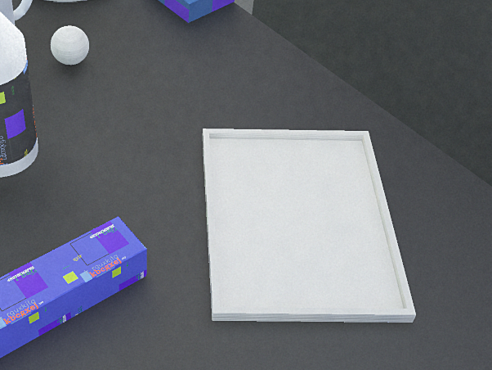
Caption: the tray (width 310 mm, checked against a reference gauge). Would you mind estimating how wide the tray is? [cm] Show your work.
Physical size = 31.0 cm, as given
So the width is 31.0 cm.
